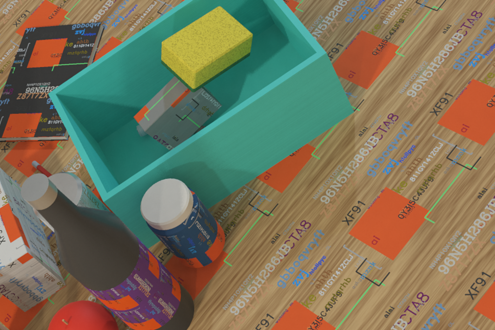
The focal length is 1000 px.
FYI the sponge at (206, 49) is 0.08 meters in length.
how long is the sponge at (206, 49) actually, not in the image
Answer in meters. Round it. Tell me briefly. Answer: 0.08 meters end to end.
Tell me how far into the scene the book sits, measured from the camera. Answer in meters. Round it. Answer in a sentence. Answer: That's 1.13 meters.
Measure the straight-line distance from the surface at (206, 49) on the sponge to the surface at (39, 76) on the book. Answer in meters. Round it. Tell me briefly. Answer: Straight line: 0.27 meters.
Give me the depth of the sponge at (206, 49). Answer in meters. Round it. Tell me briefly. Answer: 0.92 meters from the camera.
